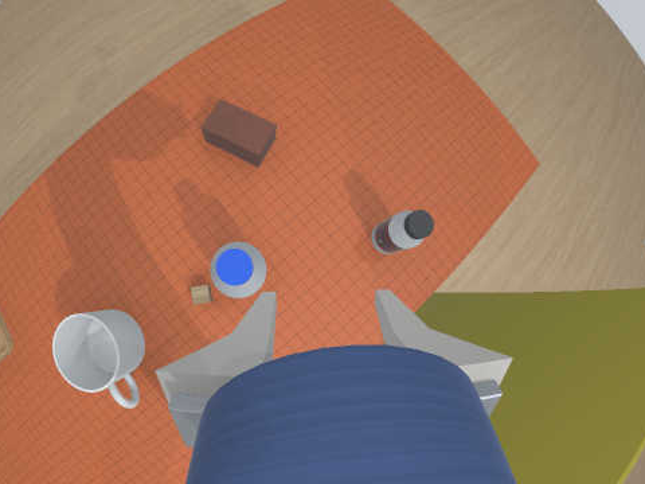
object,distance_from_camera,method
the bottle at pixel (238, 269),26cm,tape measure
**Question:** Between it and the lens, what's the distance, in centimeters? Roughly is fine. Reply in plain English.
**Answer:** The range from the camera to the bottle at pixel (238, 269) is 26cm.

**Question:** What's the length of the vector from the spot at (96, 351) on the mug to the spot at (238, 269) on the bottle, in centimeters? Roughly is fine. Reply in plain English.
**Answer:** Straight-line distance, the spot at (96, 351) on the mug to the spot at (238, 269) on the bottle: 26cm.

